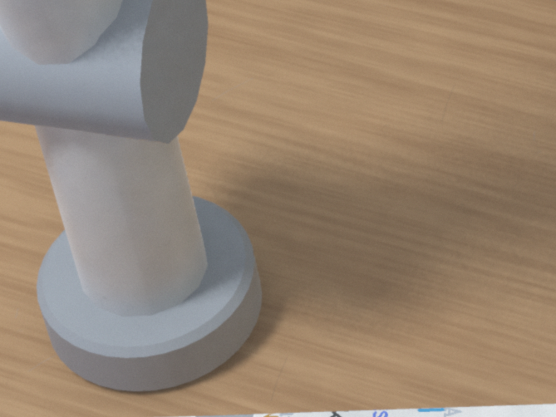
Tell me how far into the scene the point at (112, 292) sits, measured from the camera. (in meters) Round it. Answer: 1.5 m
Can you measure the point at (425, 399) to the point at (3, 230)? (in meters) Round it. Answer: 0.3 m
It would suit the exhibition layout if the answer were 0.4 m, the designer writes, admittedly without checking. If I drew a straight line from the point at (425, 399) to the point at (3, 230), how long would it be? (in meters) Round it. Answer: 0.3 m
